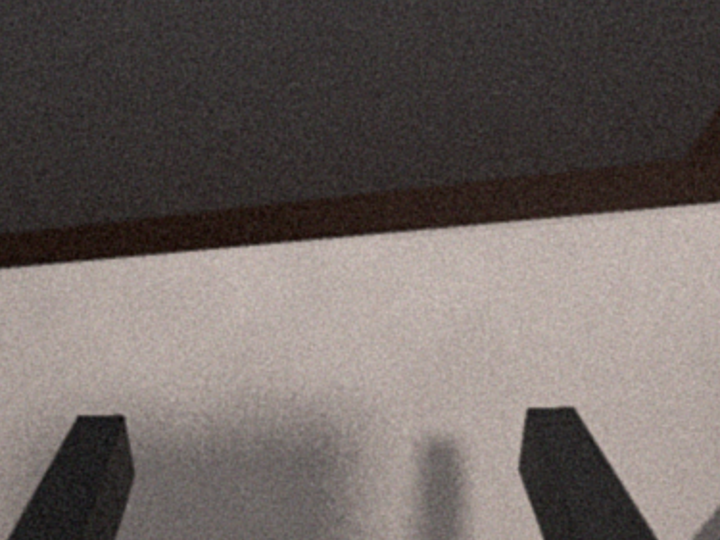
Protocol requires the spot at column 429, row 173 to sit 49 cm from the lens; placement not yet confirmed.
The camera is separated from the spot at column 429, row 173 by 105 cm.
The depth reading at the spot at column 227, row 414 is 17 cm.
